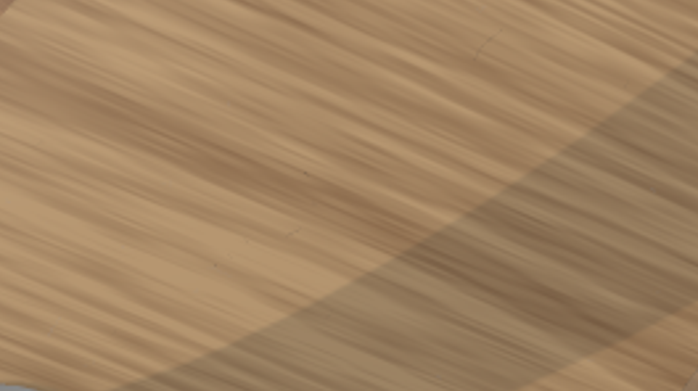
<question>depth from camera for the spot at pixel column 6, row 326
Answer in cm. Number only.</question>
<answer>44.3</answer>
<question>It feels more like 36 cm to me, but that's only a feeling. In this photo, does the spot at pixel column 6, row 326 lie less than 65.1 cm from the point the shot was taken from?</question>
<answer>yes</answer>
